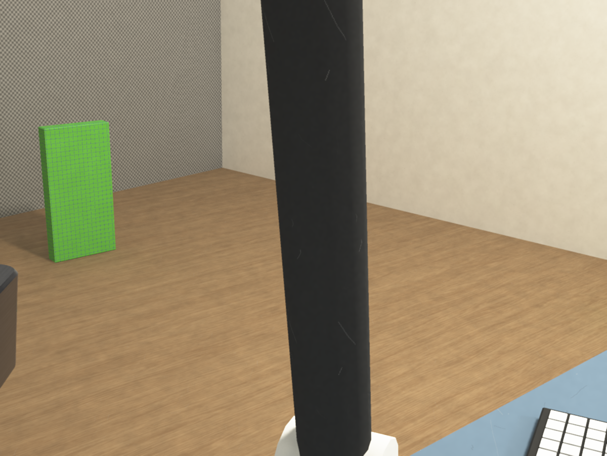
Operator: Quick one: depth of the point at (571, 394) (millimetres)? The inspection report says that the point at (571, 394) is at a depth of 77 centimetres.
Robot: 770 millimeters
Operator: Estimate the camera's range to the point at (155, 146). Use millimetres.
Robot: roughly 4124 millimeters
